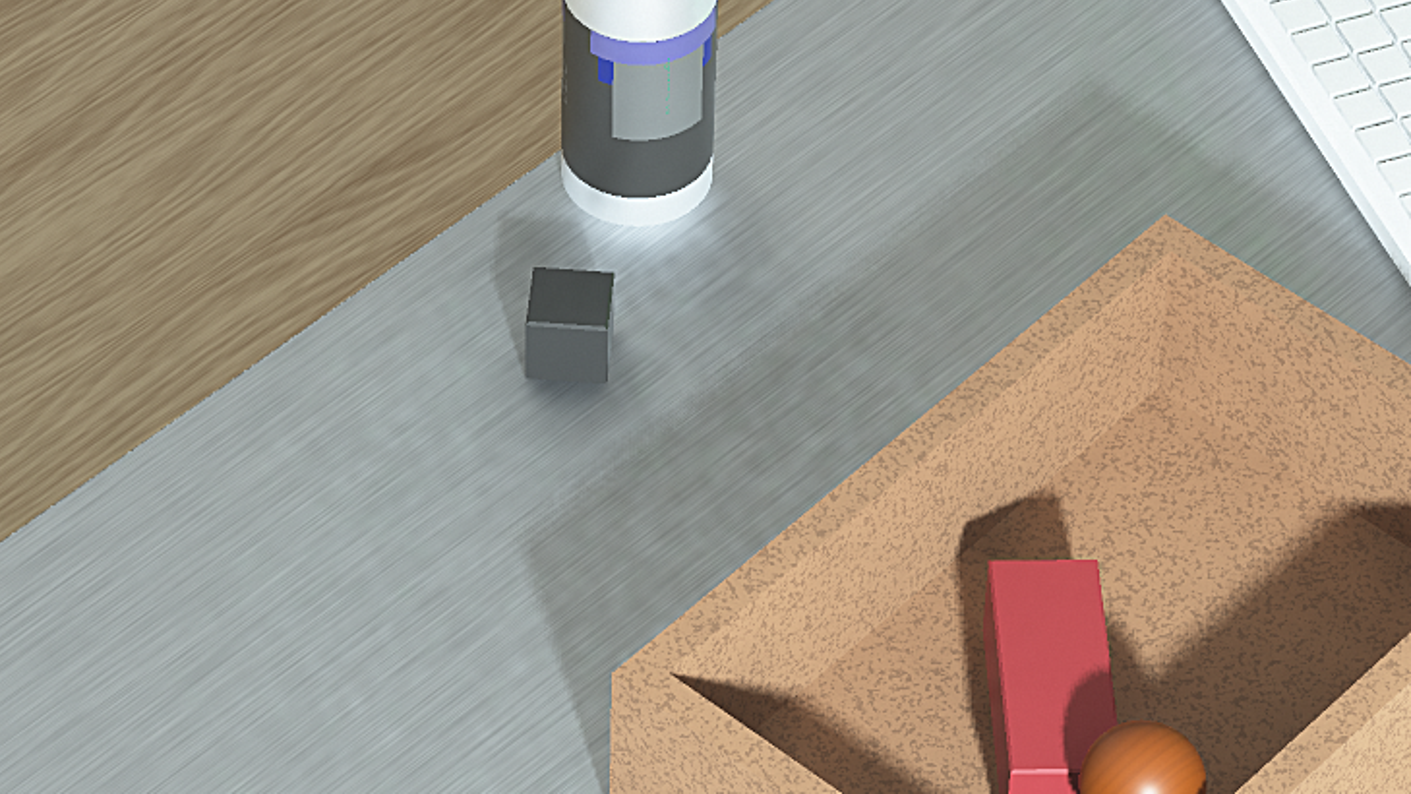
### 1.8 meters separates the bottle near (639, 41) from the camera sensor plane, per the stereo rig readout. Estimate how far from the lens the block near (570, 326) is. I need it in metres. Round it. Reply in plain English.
It's 1.8 meters away.

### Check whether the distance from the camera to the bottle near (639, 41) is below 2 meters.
yes

